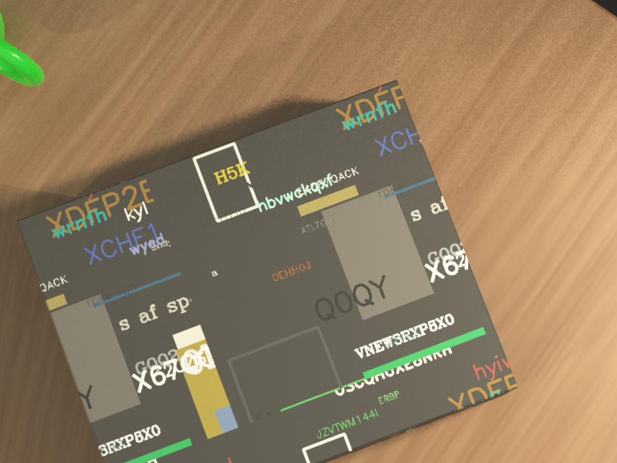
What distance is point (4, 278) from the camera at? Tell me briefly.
Around 42.9in.

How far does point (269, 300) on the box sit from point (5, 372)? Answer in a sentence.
It comes to 6.2in.

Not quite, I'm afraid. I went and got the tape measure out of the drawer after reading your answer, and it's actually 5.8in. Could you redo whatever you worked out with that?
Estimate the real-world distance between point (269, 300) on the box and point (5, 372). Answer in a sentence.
The answer is 5.8in.

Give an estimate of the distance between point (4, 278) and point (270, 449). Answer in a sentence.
It comes to 6.7in.

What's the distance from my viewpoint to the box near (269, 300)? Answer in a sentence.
It's 37.6in away.

